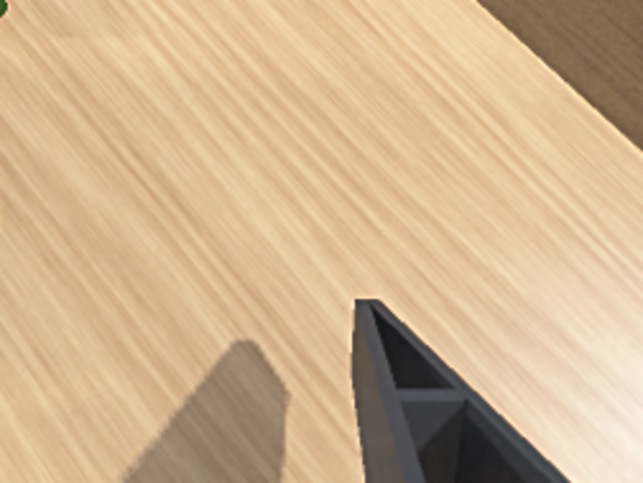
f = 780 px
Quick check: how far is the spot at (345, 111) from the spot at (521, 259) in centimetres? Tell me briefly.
Around 3.6 cm, point to point.
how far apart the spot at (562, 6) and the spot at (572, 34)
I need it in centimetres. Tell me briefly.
Just about 5.1 cm.
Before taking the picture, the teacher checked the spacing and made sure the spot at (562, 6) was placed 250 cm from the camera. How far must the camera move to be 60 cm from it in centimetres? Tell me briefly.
It works out to 190 cm.
